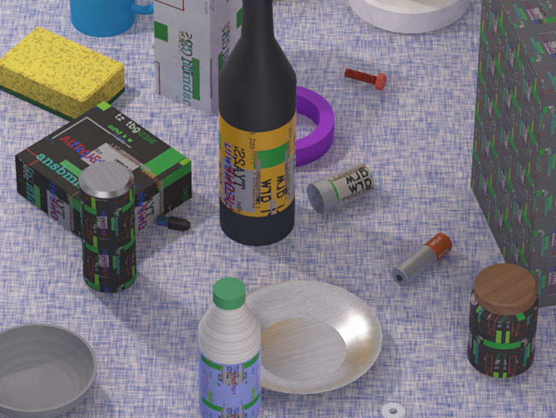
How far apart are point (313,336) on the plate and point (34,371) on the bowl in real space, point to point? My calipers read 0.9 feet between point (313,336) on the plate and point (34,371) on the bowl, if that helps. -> 0.9 feet
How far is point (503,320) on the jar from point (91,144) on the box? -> about 1.6 feet
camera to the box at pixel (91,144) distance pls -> about 11 feet
